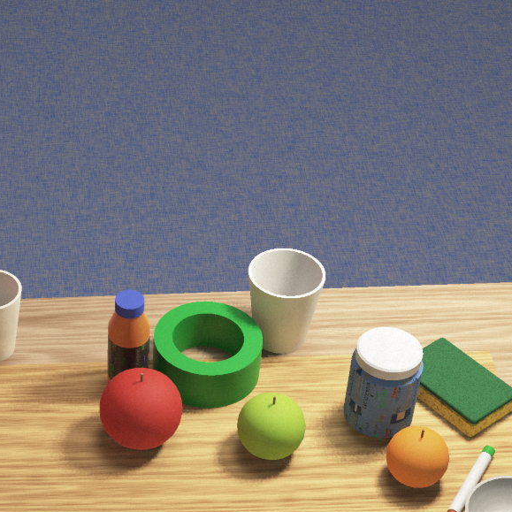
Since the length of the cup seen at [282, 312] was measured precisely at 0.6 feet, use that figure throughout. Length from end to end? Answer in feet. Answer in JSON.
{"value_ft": 0.6}
